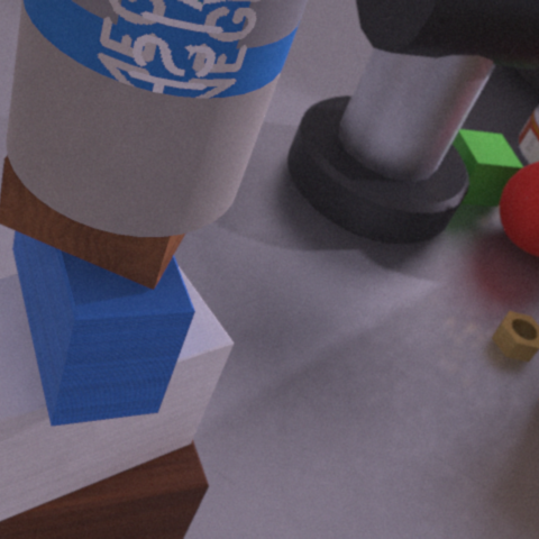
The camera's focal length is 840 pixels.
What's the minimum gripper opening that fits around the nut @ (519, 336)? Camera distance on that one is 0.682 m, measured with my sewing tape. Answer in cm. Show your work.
Depth = 68.2 cm, as given
Endpoints: (501, 323), (537, 350)
Apparent span = √((537 − 501)² + (350 − 323)²) = 45 px
True span = depth × apparent span ÷ focal length = 68.2 × 45 ÷ 840 = 3.7 cm
